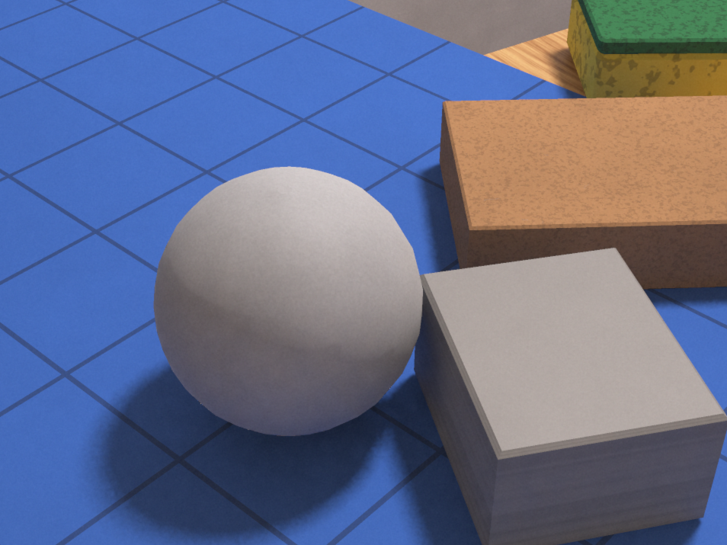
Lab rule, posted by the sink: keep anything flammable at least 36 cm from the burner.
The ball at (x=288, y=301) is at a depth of 26.8 cm.
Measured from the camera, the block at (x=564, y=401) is 27.2 cm away.
